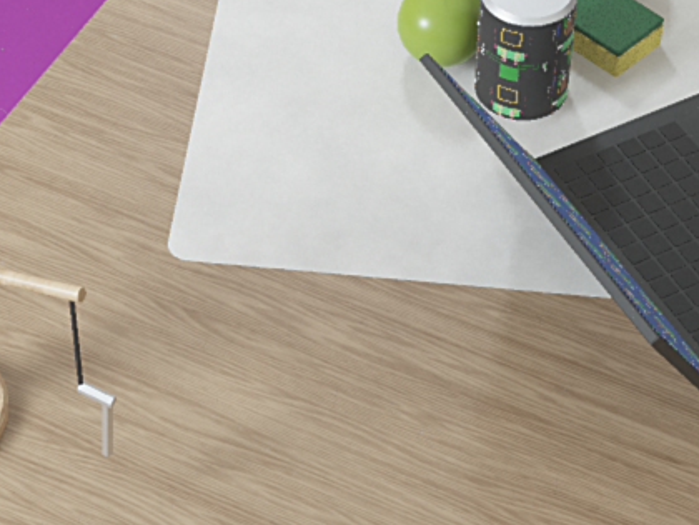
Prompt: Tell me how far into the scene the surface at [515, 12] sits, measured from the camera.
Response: 1.98 m

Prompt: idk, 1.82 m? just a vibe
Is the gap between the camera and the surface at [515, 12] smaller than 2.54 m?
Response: Yes

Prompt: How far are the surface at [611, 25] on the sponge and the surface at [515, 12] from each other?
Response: 0.14 m

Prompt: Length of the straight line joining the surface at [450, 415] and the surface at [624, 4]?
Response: 0.43 m

